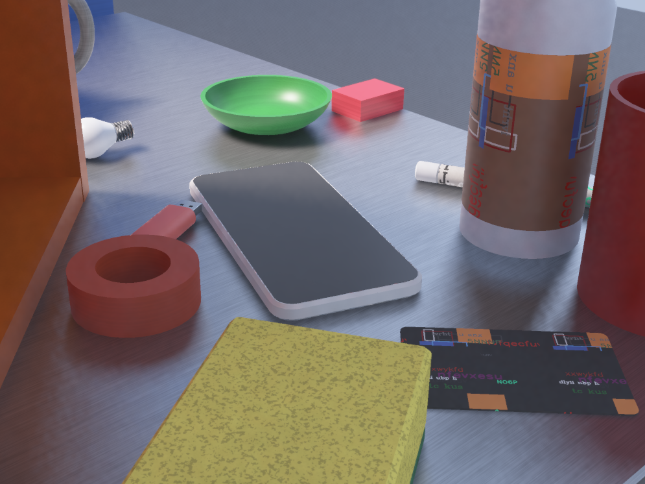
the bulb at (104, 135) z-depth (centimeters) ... 53
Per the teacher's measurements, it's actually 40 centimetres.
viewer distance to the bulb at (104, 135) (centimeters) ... 40
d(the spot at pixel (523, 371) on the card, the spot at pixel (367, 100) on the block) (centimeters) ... 22
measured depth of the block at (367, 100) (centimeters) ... 45
